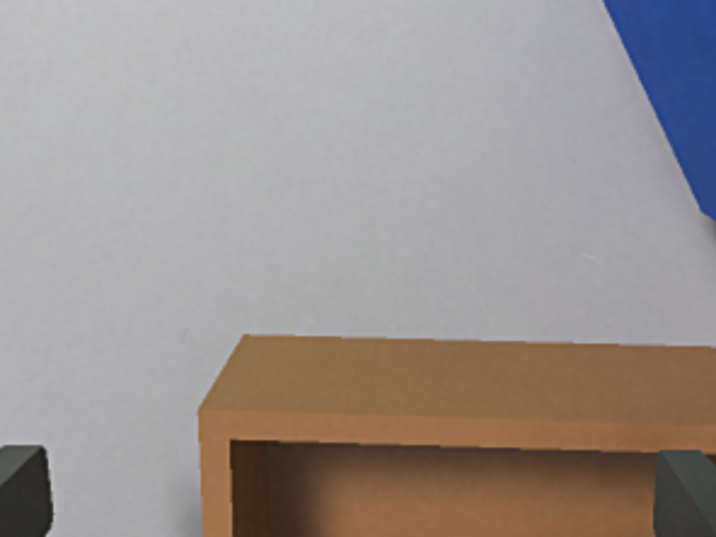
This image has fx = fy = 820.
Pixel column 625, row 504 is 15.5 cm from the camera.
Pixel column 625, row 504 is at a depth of 15.5 cm.
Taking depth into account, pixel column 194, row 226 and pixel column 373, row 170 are 3.4 cm apart.
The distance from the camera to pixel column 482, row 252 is 14.7 cm.
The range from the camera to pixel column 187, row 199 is 14.8 cm.
